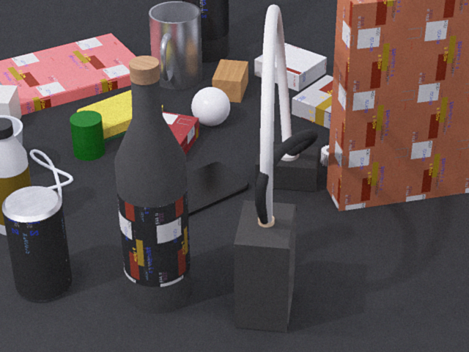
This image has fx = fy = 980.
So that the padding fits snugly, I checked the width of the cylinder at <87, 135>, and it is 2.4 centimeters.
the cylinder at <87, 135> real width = 2.4 centimeters
